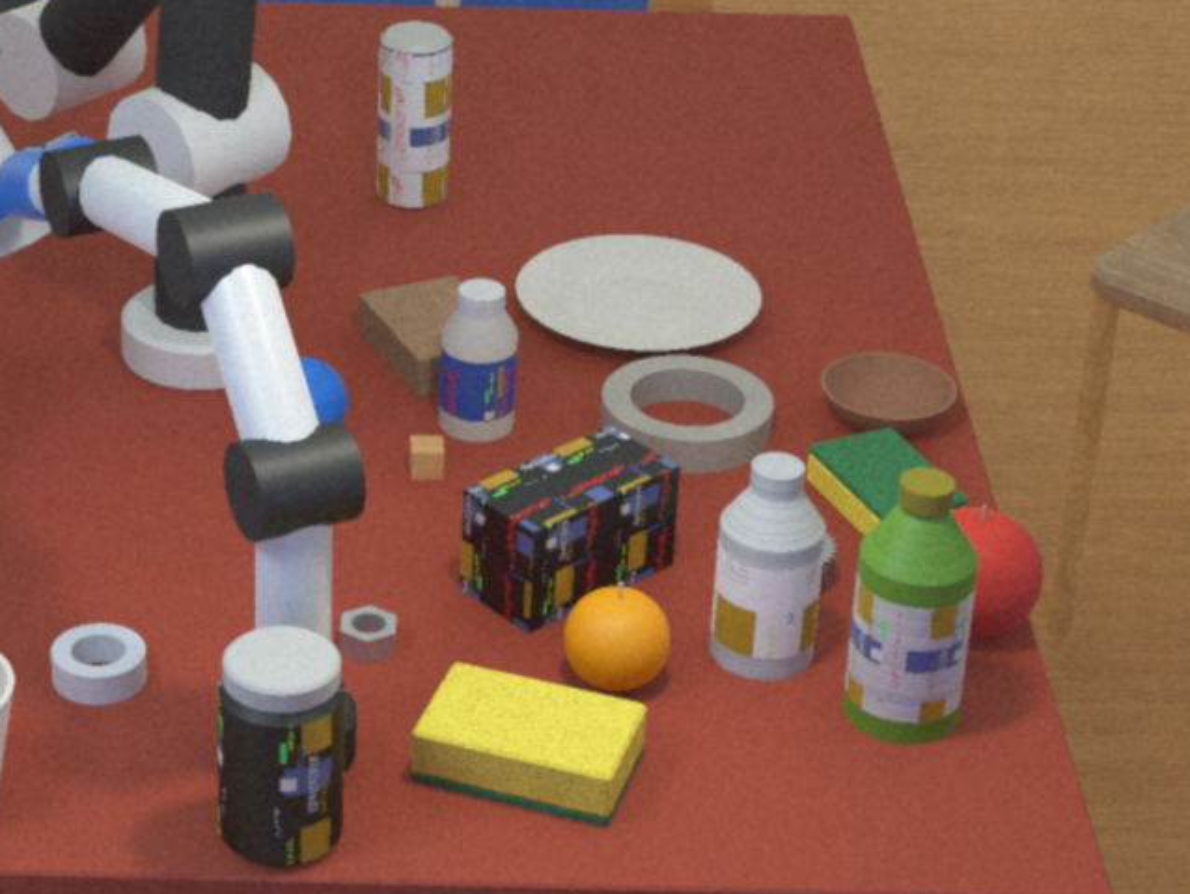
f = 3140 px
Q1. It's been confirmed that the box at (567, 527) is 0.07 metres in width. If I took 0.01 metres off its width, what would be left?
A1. 0.06 metres

